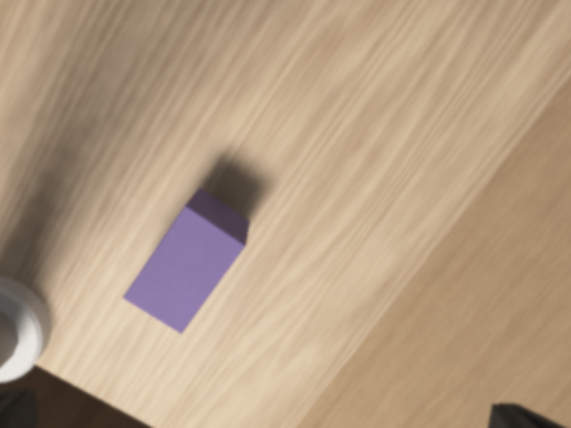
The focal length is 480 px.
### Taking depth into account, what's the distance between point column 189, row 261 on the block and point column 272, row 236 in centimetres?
~8.6 cm

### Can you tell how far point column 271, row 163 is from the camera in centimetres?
~38 cm

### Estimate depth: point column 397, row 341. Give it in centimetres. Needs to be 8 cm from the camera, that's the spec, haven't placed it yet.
~112 cm

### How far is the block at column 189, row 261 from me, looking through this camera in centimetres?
~32.9 cm

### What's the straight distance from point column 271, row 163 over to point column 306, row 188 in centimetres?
~3.5 cm

